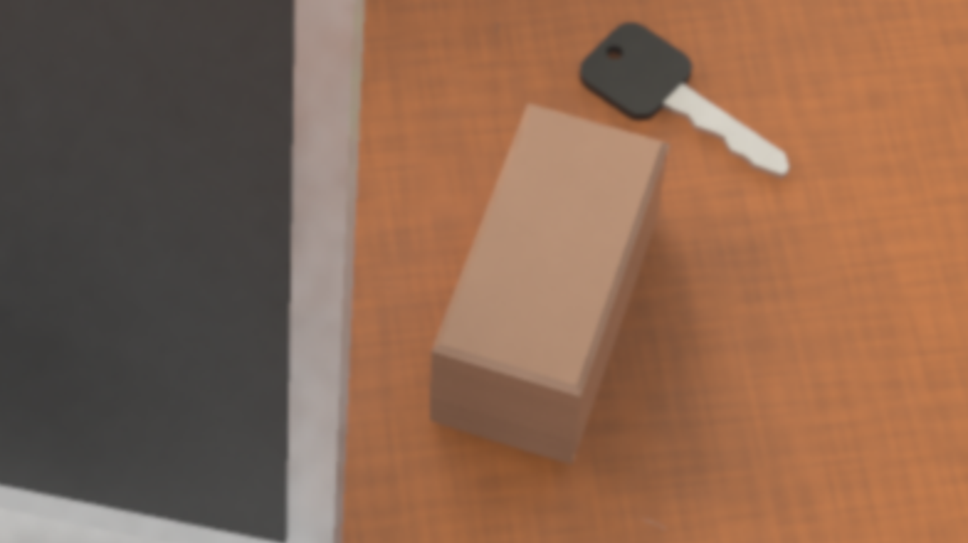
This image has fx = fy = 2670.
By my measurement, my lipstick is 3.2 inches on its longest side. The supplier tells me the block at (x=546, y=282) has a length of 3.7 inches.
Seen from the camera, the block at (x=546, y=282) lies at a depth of 28.7 inches.
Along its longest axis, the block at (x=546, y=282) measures 3.7 inches.
